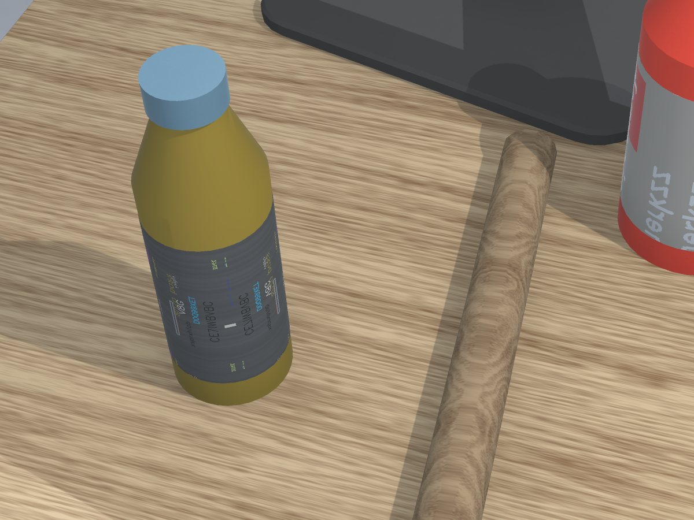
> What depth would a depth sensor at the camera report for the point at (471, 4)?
About 728 millimetres.
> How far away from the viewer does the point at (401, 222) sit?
About 635 millimetres.
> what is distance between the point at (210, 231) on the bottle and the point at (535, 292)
About 170 millimetres.
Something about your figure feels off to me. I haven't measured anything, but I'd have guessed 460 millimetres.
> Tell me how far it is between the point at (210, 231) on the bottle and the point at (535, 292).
About 170 millimetres.
